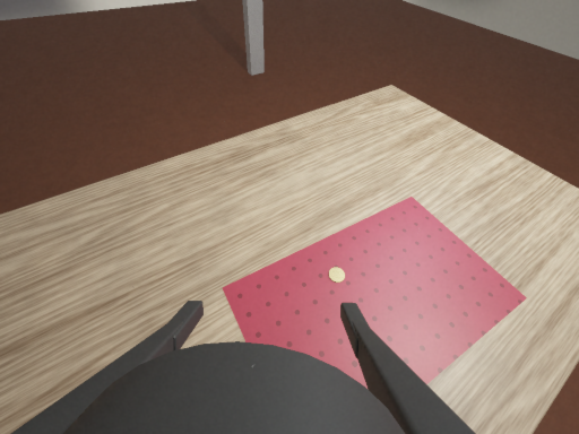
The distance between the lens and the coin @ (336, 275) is 34.9 centimeters.
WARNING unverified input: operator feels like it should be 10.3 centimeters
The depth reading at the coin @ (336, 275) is 34.9 centimeters.
